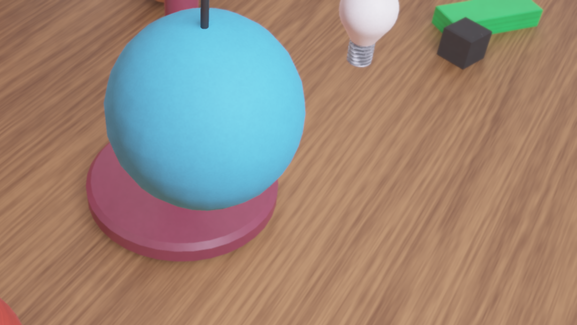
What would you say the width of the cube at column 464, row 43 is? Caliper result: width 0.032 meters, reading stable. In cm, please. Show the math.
Physical size = 3.2 cm (your figure)
Answer: 3.2 cm
